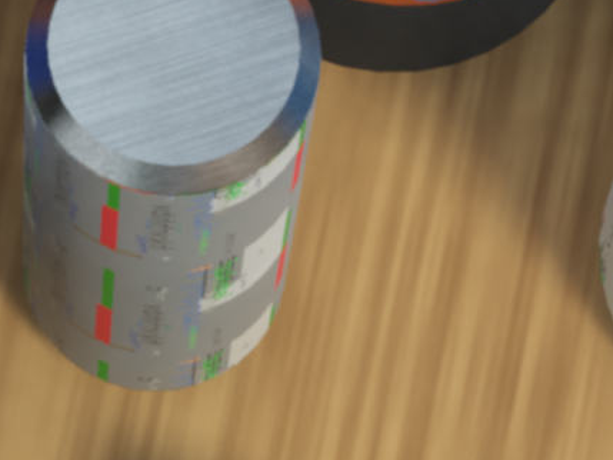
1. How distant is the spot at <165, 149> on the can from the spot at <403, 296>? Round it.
about 14 centimeters
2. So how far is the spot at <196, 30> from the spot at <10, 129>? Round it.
about 14 centimeters
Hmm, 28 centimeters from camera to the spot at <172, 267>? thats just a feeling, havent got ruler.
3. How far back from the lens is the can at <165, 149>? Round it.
about 90 centimeters
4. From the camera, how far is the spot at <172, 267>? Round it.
about 95 centimeters
